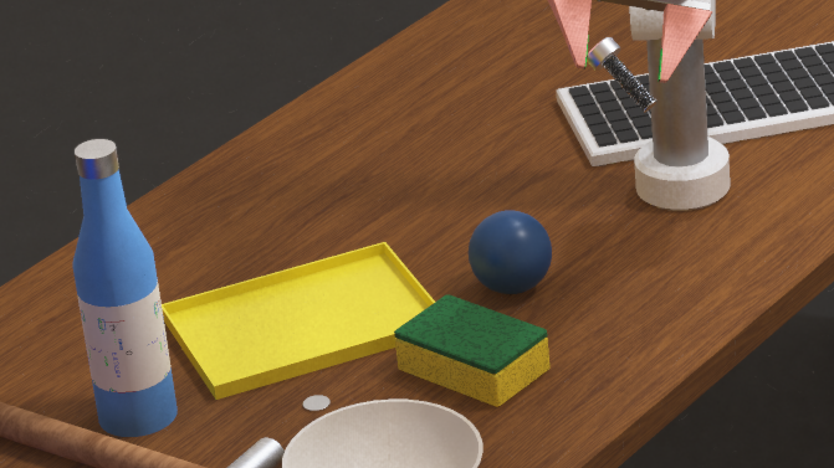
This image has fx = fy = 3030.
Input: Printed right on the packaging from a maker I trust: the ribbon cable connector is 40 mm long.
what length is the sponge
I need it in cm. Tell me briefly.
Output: Roughly 11cm at its longest.
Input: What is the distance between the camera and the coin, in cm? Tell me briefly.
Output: Around 229cm.
